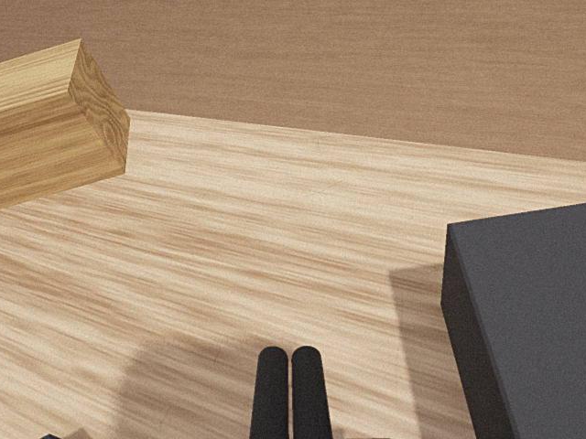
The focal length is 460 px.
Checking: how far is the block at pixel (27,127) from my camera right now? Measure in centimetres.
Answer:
19.9
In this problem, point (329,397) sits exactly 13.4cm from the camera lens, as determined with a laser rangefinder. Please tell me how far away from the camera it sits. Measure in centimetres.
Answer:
13.4
